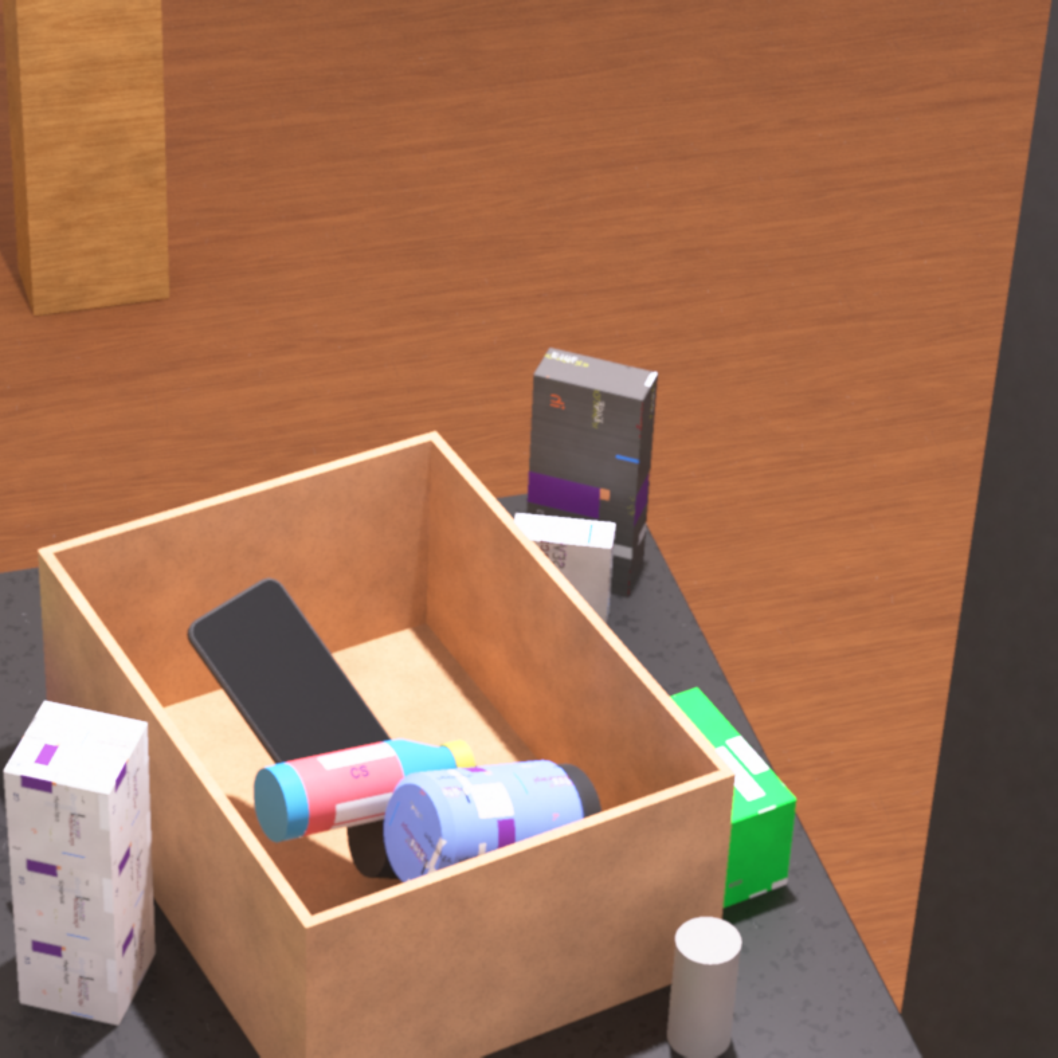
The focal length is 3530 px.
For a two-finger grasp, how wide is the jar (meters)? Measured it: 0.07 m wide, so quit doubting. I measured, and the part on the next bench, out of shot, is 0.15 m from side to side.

0.07

